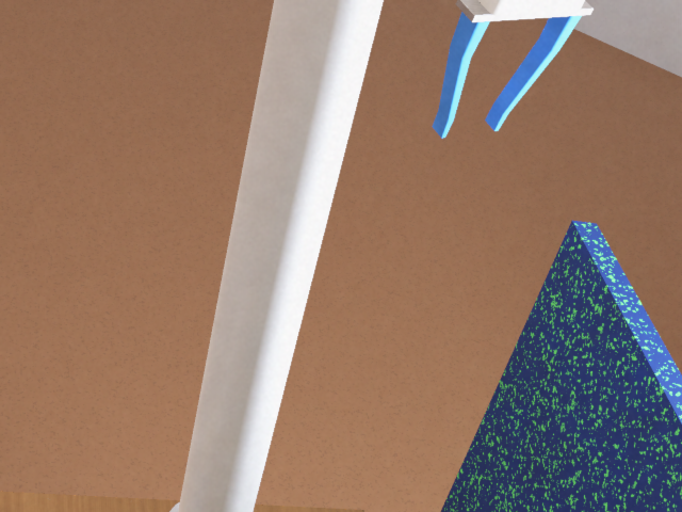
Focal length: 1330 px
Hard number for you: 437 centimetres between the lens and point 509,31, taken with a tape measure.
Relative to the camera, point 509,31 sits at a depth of 437 centimetres.
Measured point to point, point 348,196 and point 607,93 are 129 centimetres apart.
